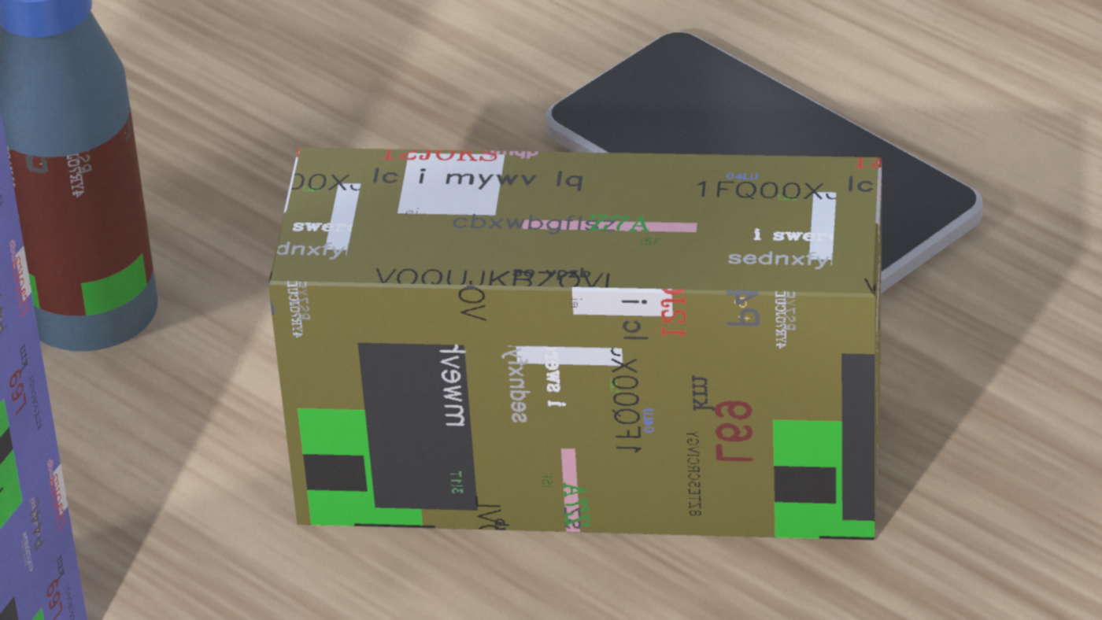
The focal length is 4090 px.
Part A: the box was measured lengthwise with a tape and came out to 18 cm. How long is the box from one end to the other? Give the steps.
True span = 18.0 cm (given)
So the length is 18.0 cm.
